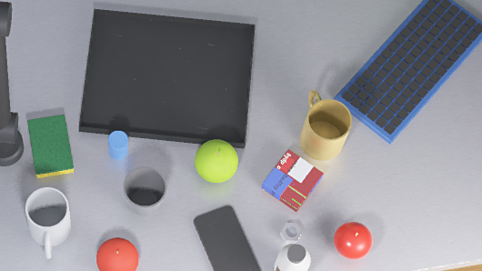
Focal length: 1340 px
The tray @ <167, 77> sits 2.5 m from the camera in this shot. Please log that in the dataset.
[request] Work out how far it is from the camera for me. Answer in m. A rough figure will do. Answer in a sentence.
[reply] The answer is 2.5 m.
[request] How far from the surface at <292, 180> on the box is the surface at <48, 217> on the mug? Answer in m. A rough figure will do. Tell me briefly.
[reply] Straight line: 0.4 m.
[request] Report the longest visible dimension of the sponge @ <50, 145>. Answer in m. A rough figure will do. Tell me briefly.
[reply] 0.1 m end to end.
